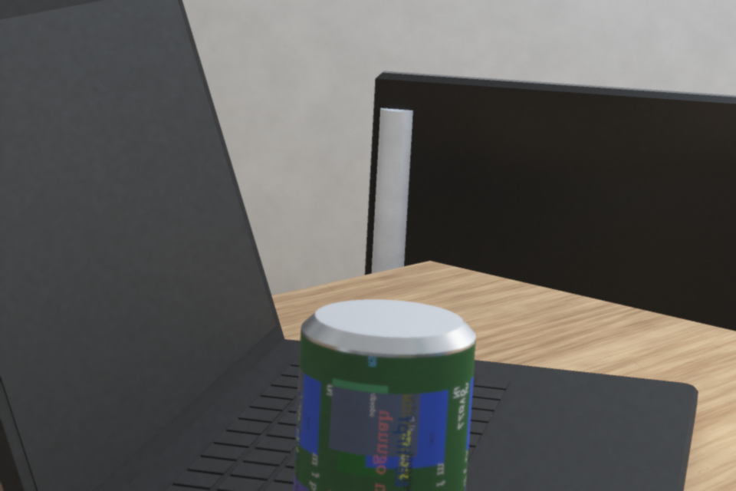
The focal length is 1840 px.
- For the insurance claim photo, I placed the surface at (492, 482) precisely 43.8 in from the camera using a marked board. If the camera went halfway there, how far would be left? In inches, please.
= 21.9
